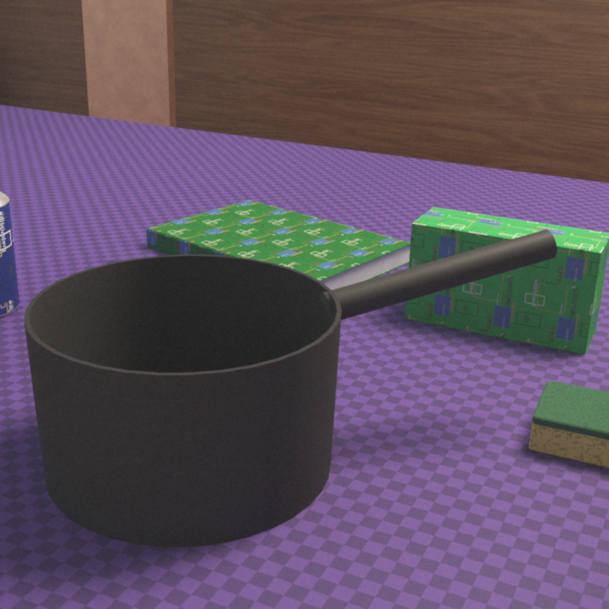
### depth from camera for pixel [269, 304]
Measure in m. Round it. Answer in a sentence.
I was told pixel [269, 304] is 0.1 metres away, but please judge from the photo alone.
In camera coordinates, pixel [269, 304] has a depth of 0.67 metres.

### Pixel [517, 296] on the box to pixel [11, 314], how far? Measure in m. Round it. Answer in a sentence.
Between pixel [517, 296] on the box and pixel [11, 314], the distance is 0.47 metres.

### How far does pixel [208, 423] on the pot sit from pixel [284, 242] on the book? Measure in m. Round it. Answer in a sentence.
As the crow flies, pixel [284, 242] on the book to pixel [208, 423] on the pot is 0.51 metres.

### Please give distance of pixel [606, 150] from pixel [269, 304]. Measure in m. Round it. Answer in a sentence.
Pixel [606, 150] and pixel [269, 304] are 2.67 metres apart.

